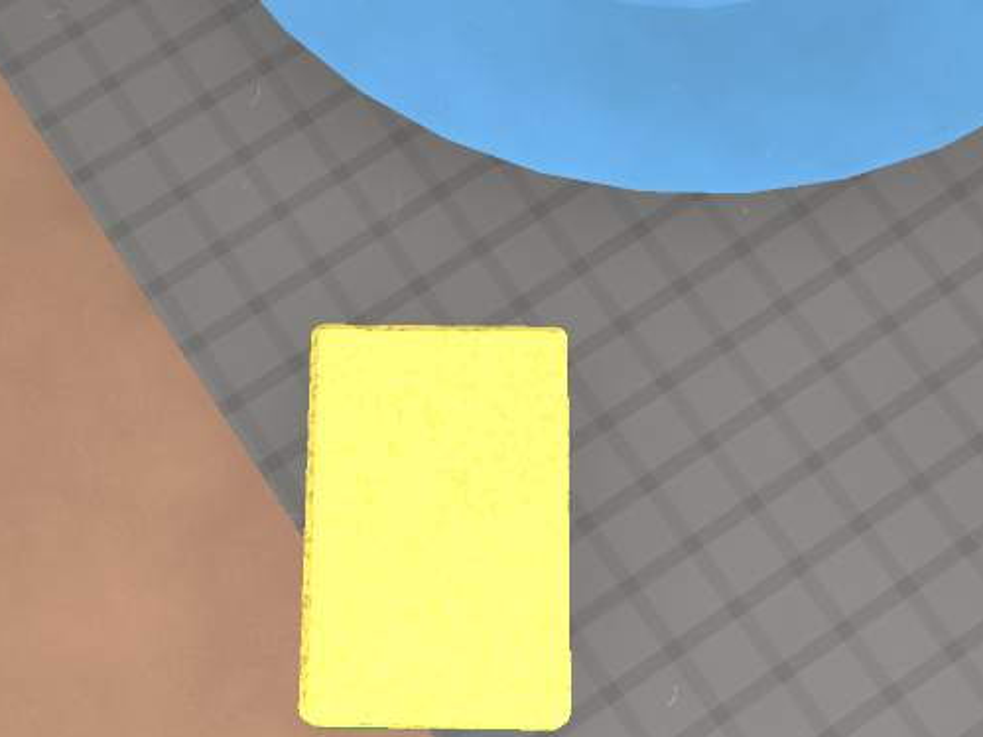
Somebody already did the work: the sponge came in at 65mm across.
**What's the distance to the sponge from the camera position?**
approx. 364mm

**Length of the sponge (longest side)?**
approx. 102mm

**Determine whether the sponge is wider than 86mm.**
nope

